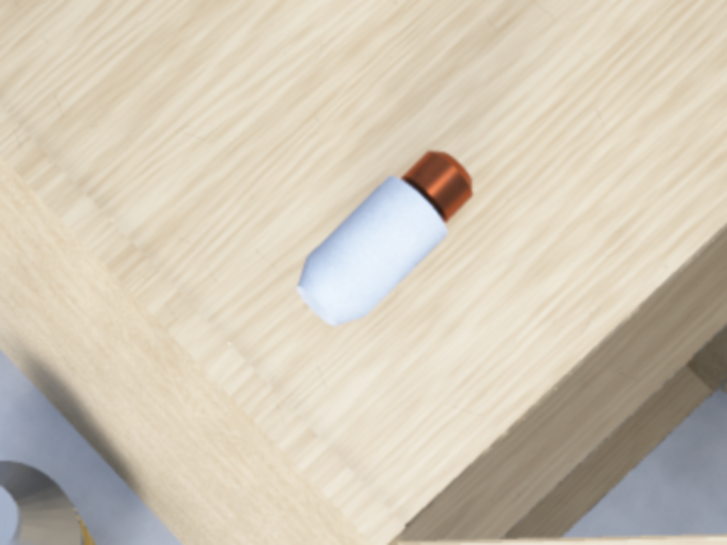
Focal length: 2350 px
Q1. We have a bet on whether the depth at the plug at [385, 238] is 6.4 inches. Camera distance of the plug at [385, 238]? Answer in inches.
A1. Seen from the camera, the plug at [385, 238] lies at a depth of 22.5 inches.

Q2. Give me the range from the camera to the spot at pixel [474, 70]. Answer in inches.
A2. The spot at pixel [474, 70] sits 23.8 inches from the camera.

